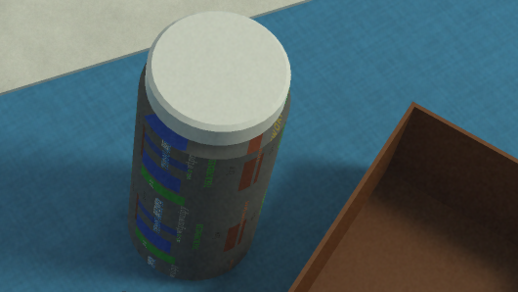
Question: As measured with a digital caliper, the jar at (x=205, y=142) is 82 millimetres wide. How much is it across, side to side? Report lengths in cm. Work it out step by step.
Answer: Physical size ~ 8.2 cm (your figure)
So the width is 8.2 cm.
